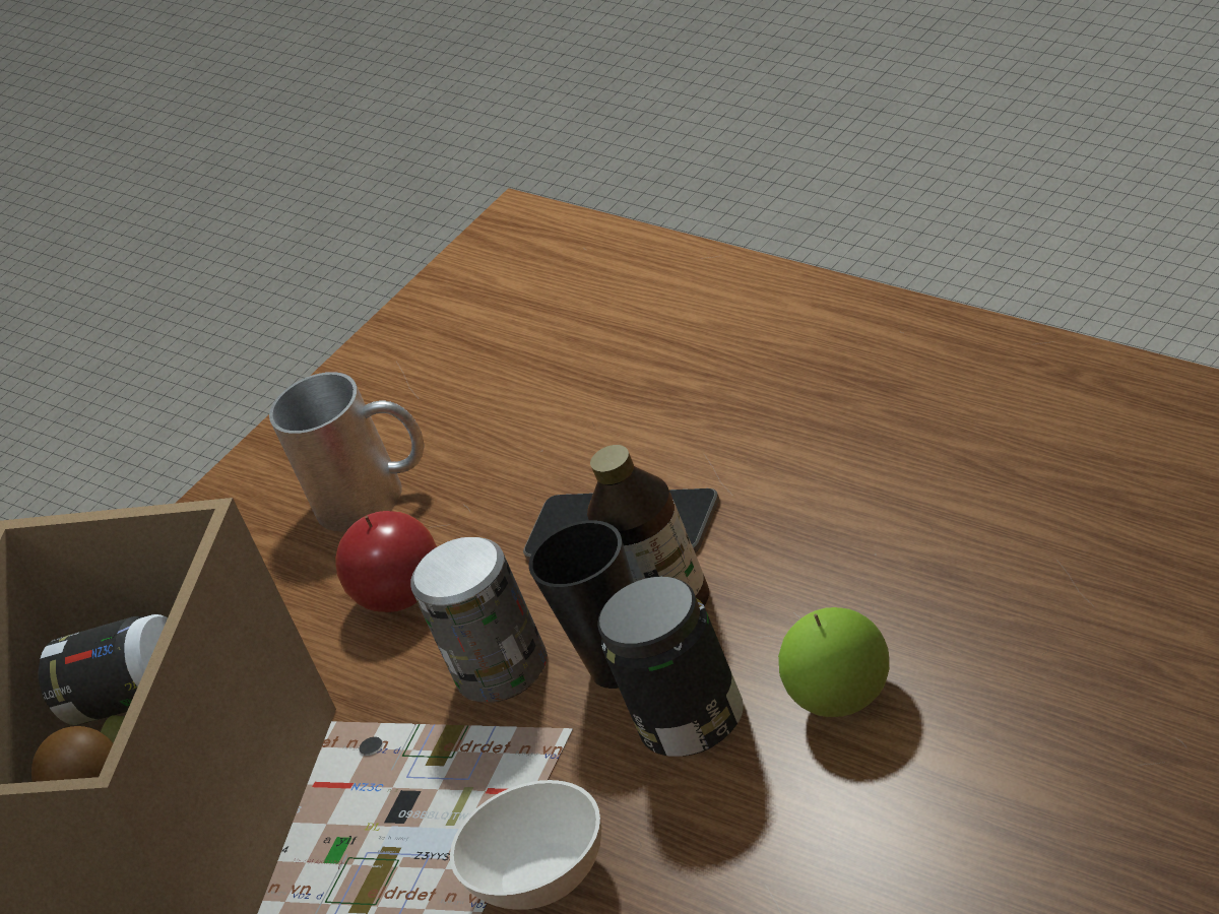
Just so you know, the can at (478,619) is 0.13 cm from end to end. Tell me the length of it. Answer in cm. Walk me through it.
0.13 cm can't be right, so I'll go by the picture.
Distance ≈ 321.0 cm
Endpoints: (445, 543), (512, 696)
Apparent size = √((512 − 445)² + (696 − 543)²) = 167 px
Focal length ≈ 4260 px
Real size = distance × apparent size ÷ focal length = 321.0 × 167 ÷ 4260 = 12.6 cm
